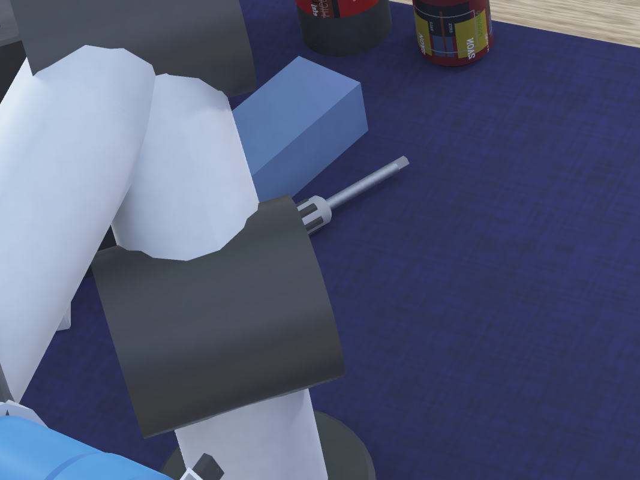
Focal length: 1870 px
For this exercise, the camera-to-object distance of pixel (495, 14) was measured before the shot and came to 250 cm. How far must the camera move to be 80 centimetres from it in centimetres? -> 170
